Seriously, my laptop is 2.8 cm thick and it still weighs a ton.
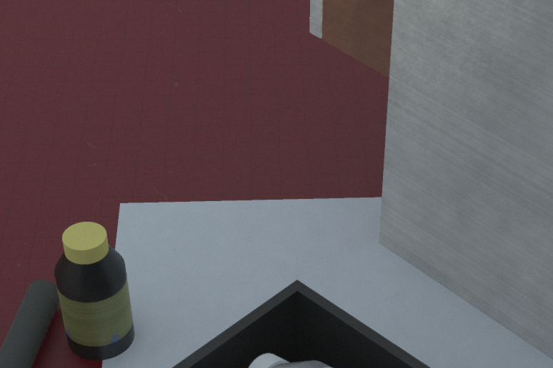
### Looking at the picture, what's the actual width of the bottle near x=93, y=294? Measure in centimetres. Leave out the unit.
4.8

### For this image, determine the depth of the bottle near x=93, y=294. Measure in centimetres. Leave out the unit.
79.8

